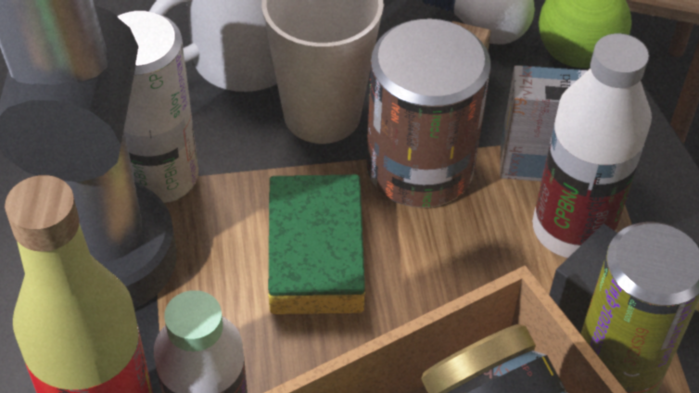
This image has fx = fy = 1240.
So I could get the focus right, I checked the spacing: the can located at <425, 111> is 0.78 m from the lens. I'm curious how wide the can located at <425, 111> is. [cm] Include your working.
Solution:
Depth = 78.0 cm (your figure)
Edge pixels: (369, 110), (482, 116)
Apparent span = sqrt((482 - 369)^2 + (116 - 110)^2) = 113 px
Actual span = depth * apparent span / focal length = 78.0 * 113 / 1240 = 7.1 cm
